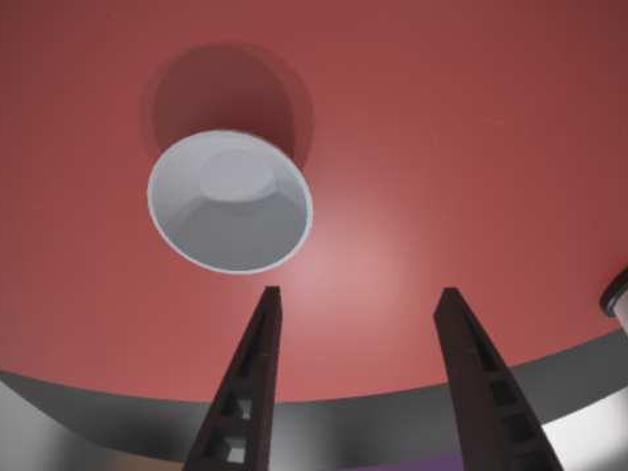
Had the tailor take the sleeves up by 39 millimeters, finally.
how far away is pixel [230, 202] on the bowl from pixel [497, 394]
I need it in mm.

183

